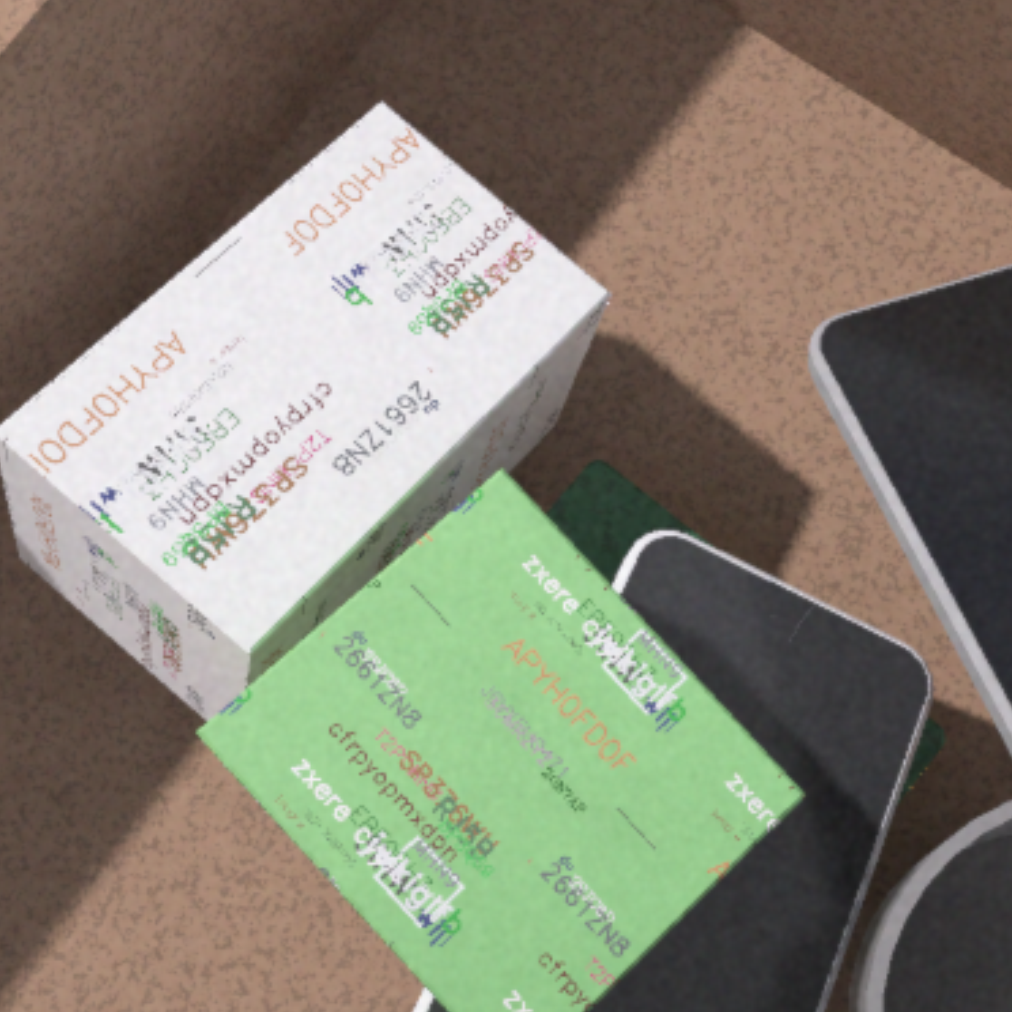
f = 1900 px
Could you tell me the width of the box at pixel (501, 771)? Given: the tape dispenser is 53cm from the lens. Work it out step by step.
Distance ≈ 34.1 cm
Opposite edges: (346, 601), (660, 940)
Size in pixels = √((660 − 346)² + (940 − 601)²) = 462 px
True size = distance × size in pixels / focal length = 34.1 × 462 / 1900 = 8.3 cm
